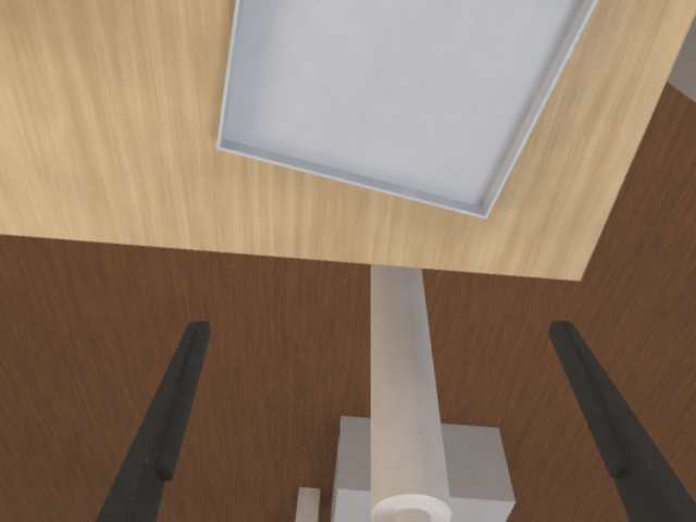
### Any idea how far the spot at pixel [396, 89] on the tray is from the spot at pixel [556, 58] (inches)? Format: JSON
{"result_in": 3.7}

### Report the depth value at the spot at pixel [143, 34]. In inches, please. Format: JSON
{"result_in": 12.3}

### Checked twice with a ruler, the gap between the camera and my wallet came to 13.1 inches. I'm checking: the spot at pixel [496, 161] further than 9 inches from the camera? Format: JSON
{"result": true}

